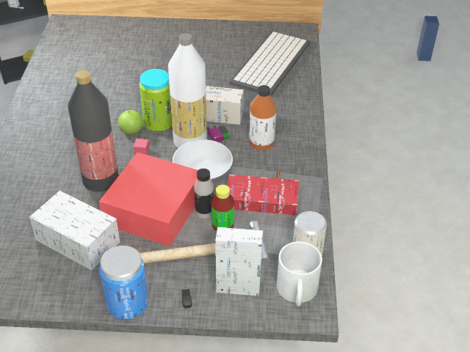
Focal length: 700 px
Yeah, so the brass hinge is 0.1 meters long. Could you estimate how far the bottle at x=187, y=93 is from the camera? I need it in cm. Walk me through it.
Physical span ≈ 8.5 cm
Endpoints: (169, 90), (205, 88)
Apparent span = √((205 - 169)² + (90 - 88)²) = 36 px
Depth = focal length · physical span / apparent span = 700 · 8.5 / 36 = 165.3 cm
